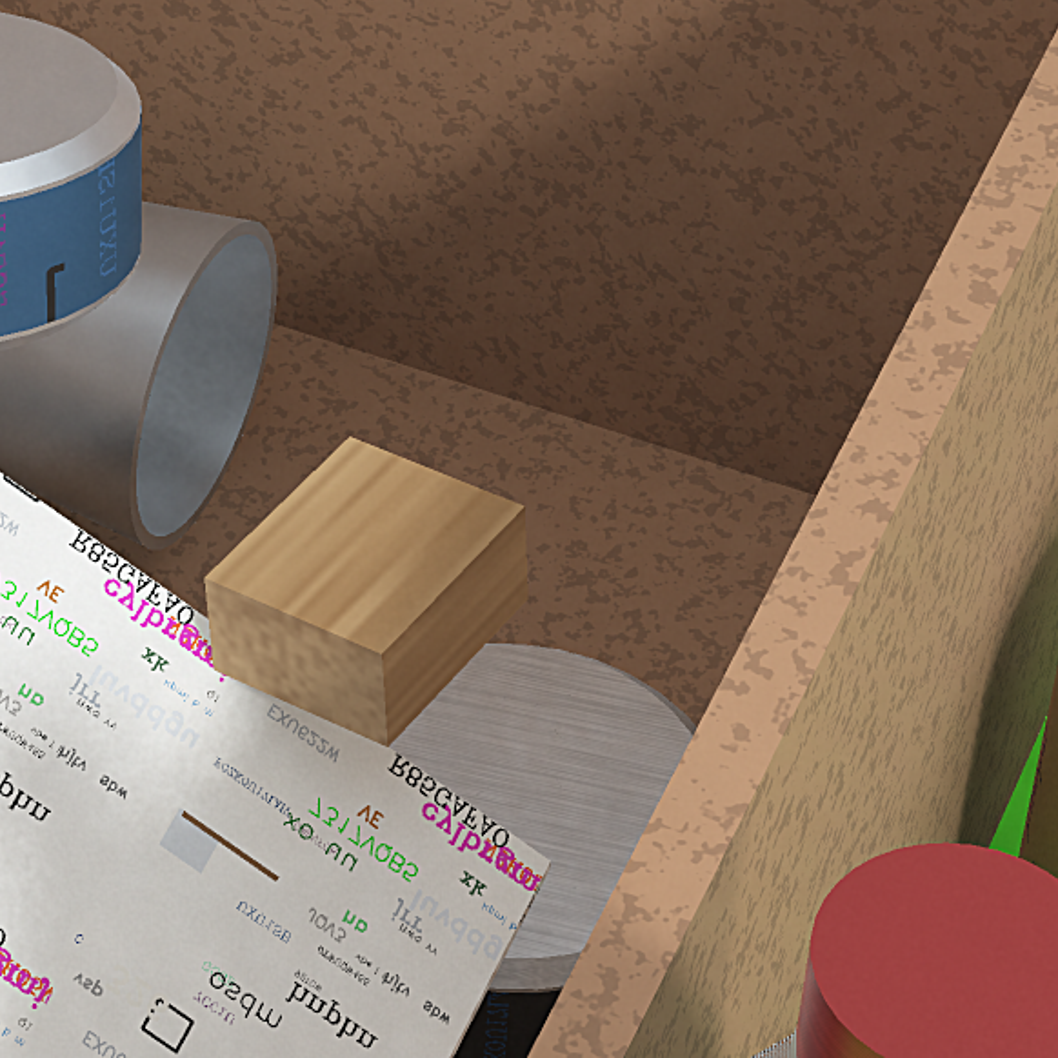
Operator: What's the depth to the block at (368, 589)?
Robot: 27.1 inches or so.
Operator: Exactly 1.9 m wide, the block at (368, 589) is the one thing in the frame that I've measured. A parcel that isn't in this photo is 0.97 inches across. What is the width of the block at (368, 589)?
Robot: That 1.9 m doesn't fit this picture. I'd estimate 1.9 inches.
